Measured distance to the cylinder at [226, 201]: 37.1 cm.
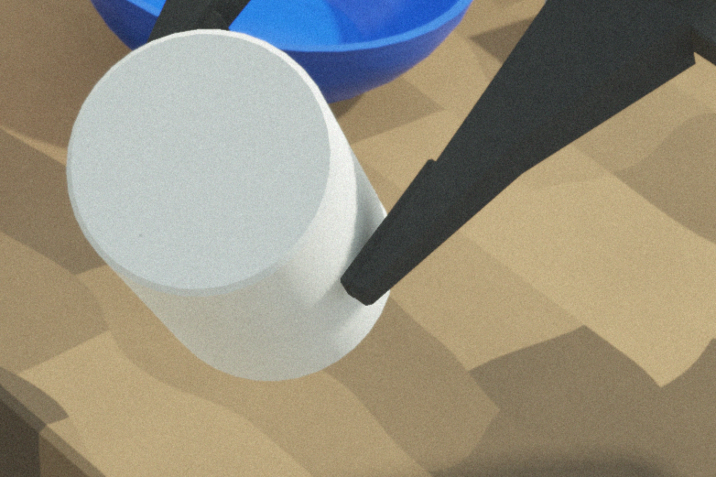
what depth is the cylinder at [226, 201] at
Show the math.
Depth = 37.1 cm (from the question)
There's nothing to calculate: the depth is 37.1 cm.
